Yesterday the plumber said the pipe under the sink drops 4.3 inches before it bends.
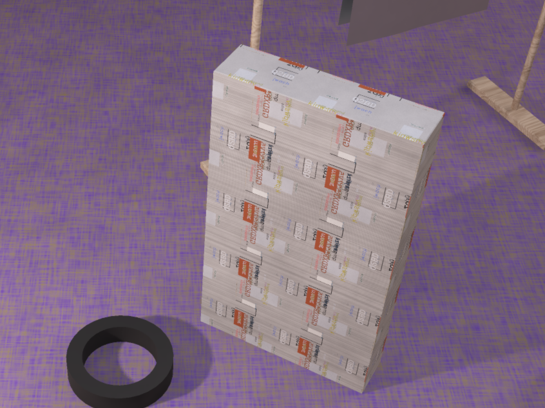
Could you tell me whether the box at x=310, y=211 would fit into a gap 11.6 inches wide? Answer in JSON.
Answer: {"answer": true}
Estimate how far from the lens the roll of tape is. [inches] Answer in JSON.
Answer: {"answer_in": 37.1}
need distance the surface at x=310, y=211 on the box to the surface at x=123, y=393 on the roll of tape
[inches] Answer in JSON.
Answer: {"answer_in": 10.1}
